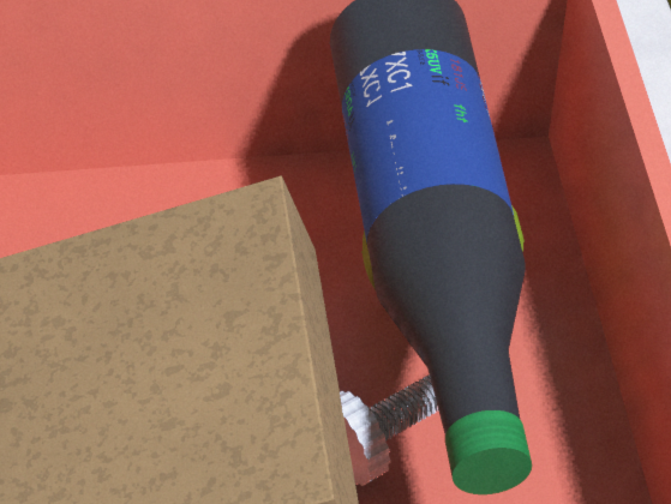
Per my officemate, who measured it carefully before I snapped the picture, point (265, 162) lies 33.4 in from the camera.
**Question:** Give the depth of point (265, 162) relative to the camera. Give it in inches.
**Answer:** 33.4

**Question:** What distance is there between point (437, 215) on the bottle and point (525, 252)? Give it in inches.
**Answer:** 5.2

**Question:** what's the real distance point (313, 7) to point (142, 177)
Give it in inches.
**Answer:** 3.8

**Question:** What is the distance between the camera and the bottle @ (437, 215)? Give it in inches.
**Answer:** 27.3

